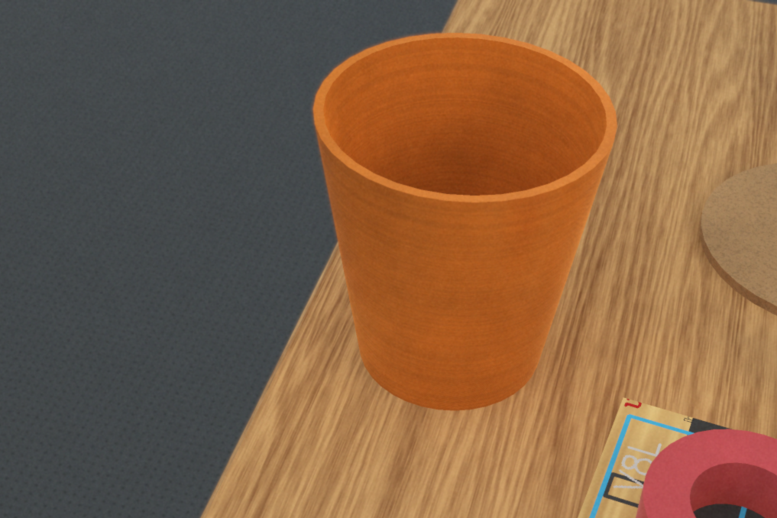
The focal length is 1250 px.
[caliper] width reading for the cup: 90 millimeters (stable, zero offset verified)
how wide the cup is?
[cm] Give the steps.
True size ≈ 9.0 cm (as stated)
Answer: 9.0 cm
